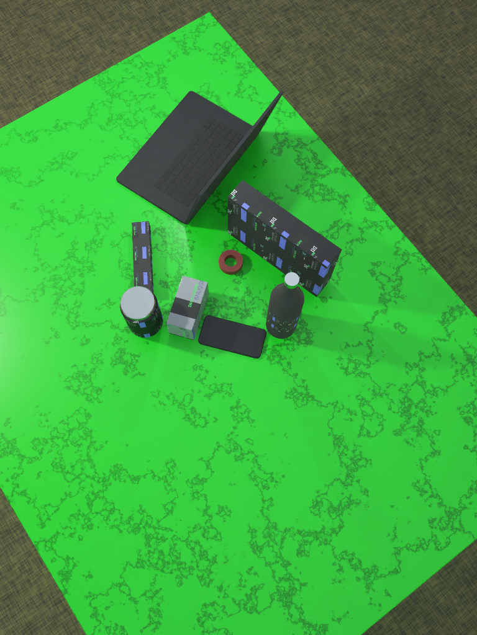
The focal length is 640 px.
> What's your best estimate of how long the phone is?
0.16 m.
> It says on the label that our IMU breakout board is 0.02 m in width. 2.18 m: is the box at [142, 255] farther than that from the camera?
No.
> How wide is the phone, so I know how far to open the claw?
0.07 m.
